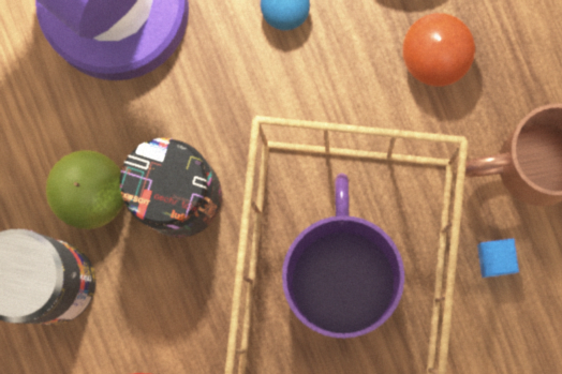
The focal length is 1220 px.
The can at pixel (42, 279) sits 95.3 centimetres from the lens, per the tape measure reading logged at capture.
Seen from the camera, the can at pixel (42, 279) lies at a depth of 95.3 centimetres.
